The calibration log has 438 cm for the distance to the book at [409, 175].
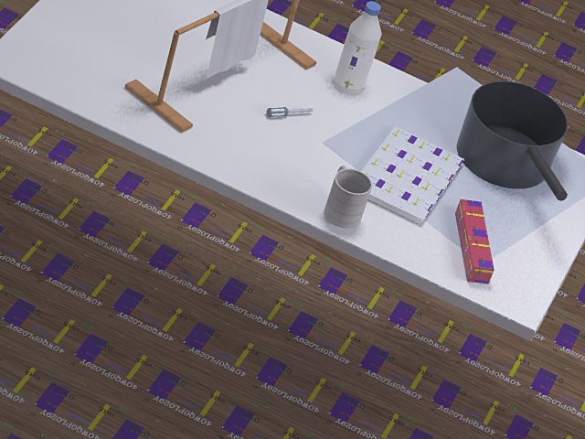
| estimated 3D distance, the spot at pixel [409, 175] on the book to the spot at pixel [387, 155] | 7 cm |
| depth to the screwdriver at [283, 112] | 444 cm |
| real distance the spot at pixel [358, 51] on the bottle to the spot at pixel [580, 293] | 121 cm |
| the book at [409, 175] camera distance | 438 cm |
